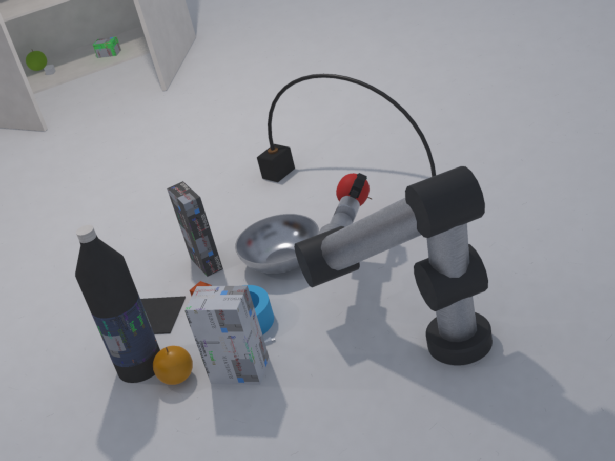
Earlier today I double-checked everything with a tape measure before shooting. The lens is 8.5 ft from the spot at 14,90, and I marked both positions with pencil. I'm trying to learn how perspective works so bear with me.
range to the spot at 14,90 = 8.5 ft
